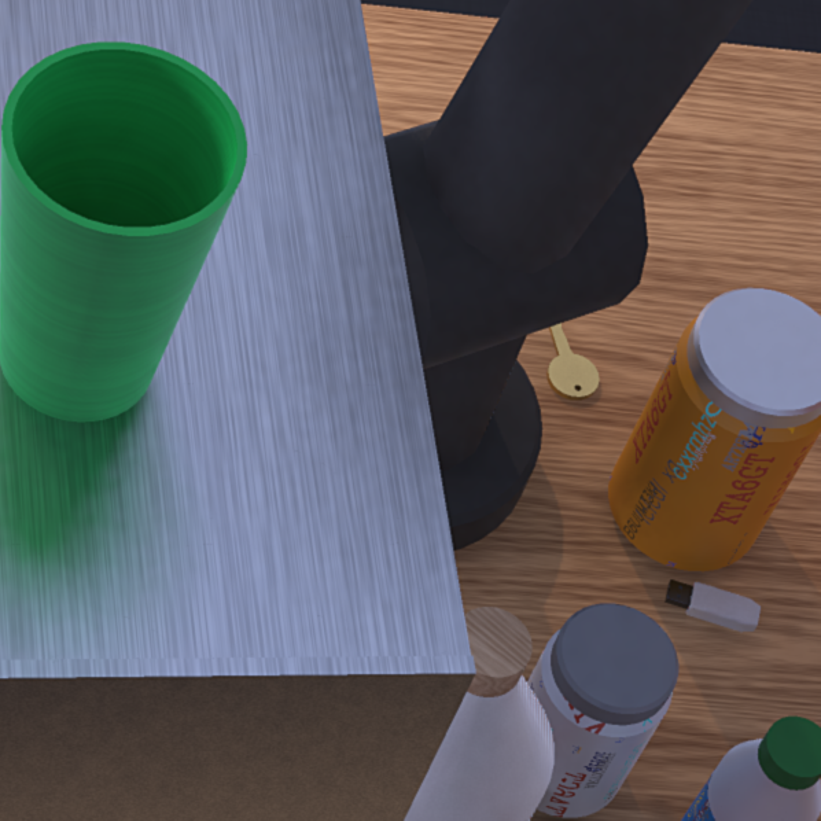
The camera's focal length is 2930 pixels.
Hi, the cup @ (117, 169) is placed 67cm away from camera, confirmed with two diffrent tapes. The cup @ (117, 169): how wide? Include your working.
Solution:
Distance from the camera ≈ 67.0 cm (given)
Edge pixels: (0, 230), (215, 232)
Apparent span = √((215 - 0)² + (232 - 230)²) = 215 px
True span = distance from the camera × apparent span / focal length = 67.0 × 215 / 2930 = 4.9 cm
